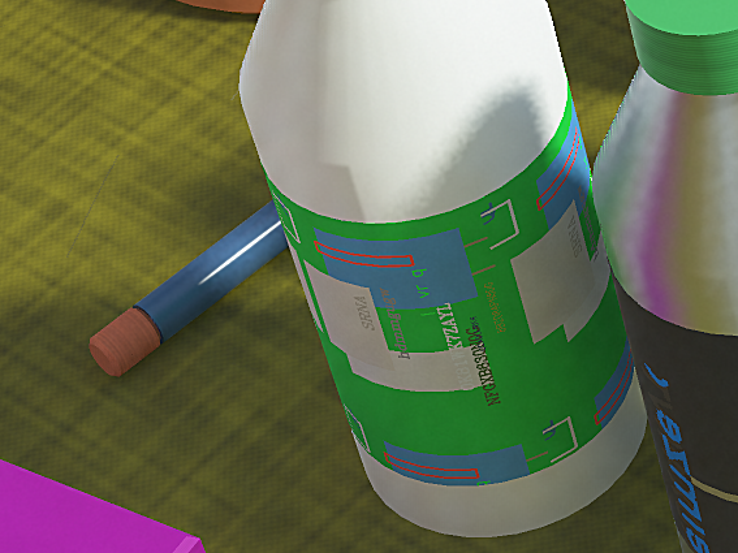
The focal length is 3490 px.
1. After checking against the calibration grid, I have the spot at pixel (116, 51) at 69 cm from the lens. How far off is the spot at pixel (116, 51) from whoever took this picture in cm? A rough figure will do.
It's 69 cm.
